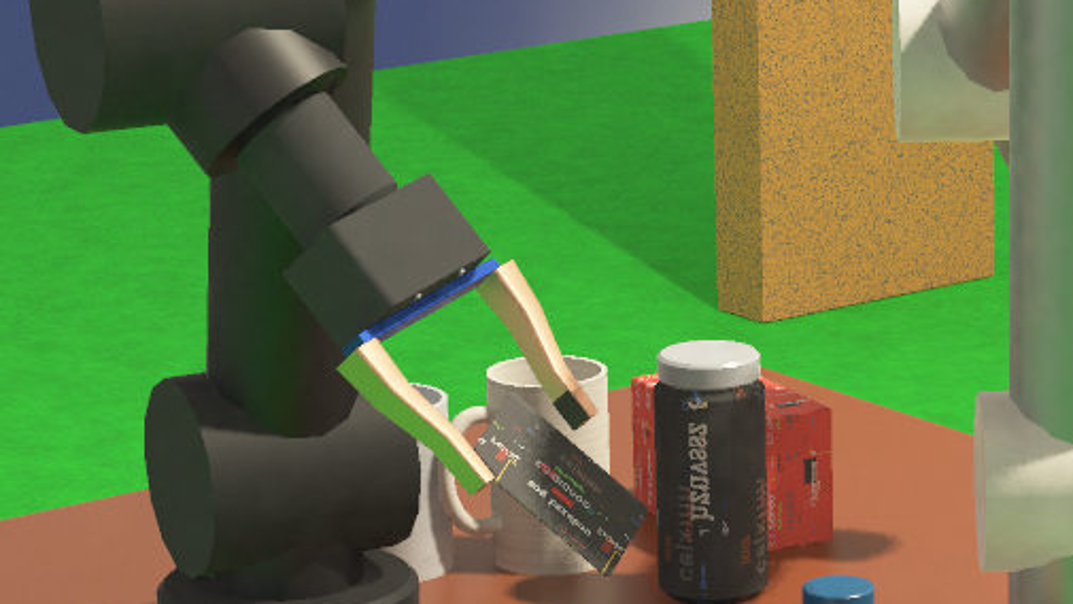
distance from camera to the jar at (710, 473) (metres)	2.3
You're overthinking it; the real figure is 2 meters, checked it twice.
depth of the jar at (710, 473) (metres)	2
